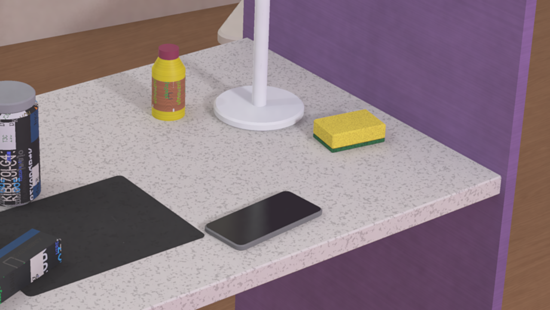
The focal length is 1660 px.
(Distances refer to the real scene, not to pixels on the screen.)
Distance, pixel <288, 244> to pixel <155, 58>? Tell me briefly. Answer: It's about 8ft.
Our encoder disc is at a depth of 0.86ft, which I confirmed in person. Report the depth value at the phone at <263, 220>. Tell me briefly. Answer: Approximately 7ft.
